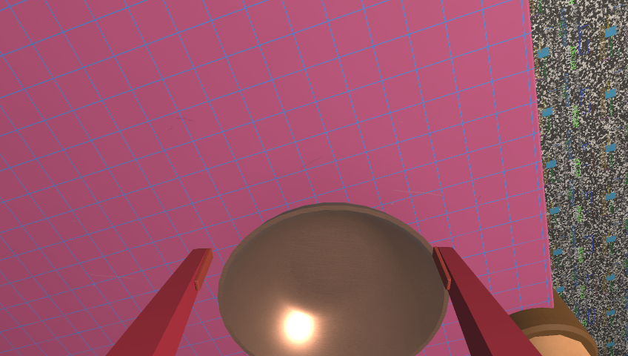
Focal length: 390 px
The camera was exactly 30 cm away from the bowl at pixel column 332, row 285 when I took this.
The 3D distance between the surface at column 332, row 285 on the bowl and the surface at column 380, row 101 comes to 14 cm.
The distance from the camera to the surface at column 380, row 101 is 24 cm.
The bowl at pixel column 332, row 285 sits 30 cm from the camera.
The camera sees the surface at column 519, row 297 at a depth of 31 cm.
